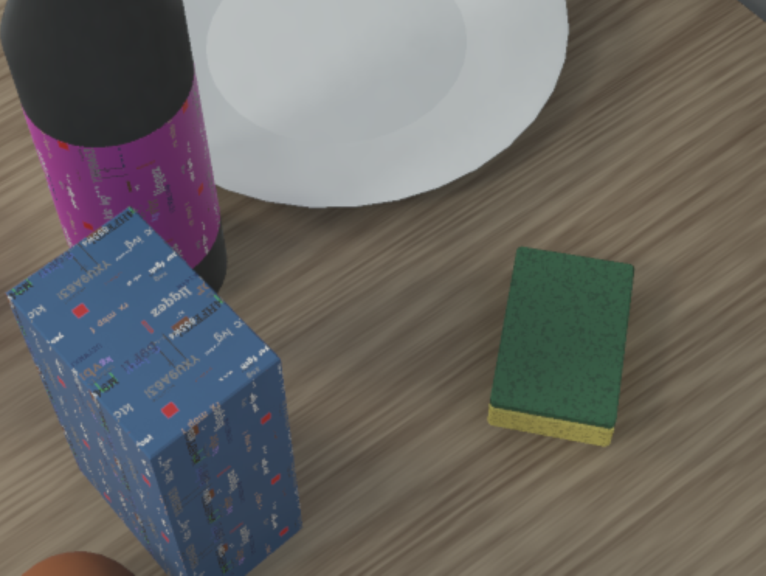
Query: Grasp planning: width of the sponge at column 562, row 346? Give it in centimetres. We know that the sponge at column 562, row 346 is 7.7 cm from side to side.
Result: 7.7
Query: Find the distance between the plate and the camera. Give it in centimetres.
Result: 111.2
